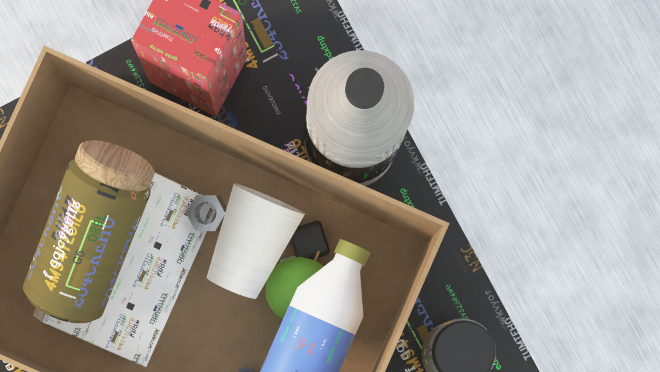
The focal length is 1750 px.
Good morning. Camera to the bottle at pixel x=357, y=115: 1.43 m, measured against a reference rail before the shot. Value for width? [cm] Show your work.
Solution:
Depth ≈ 143.0 cm (from the question)
Endpoints: (308, 91), (405, 134)
Size in the image = √((405 - 308)² + (134 - 91)²) = 106 px
Actual size = depth × size in the image / focal length = 143.0 × 106 / 1750 = 8.7 cm
